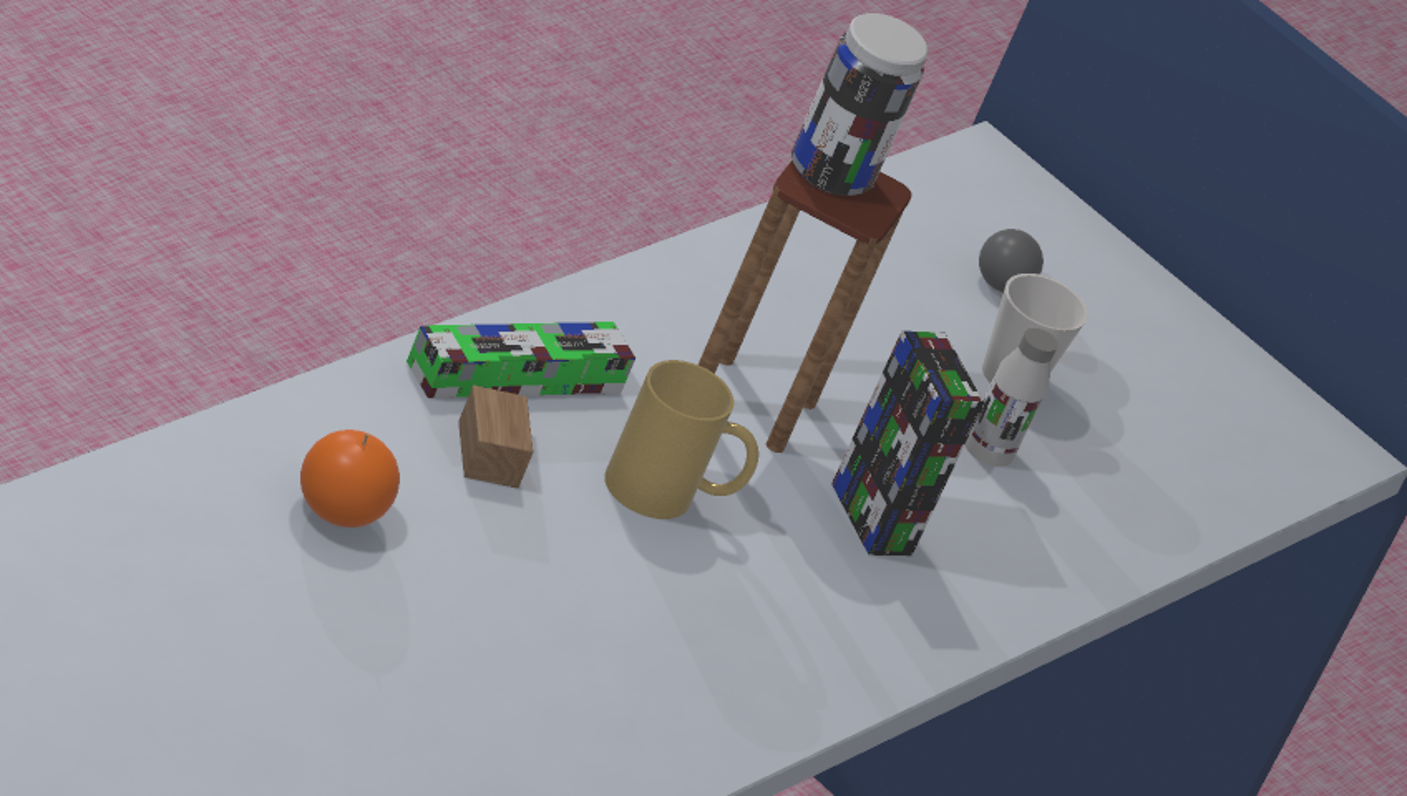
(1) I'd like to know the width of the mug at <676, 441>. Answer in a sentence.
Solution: Width-wise, the mug at <676, 441> comes in at 0.11 meters.
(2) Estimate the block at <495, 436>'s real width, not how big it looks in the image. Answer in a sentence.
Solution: The span of the block at <495, 436> from edge to edge is 0.06 meters.
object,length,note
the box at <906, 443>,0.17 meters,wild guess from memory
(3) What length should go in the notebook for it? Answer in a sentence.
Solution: The overall length of the box at <906, 443> works out to 0.18 meters.
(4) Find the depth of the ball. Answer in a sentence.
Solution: Relative to the camera, the ball sits at a depth of 5.11 meters.
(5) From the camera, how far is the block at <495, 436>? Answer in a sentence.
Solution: Measured from the camera, the block at <495, 436> is 4.66 meters away.
